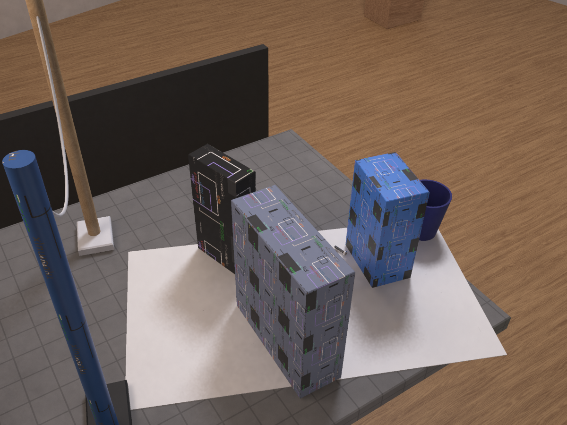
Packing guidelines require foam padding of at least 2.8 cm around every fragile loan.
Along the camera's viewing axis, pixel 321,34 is 345.6 cm out.
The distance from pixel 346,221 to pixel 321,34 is 266.2 cm.
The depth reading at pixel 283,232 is 69.2 cm.
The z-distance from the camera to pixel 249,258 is 74.6 cm.
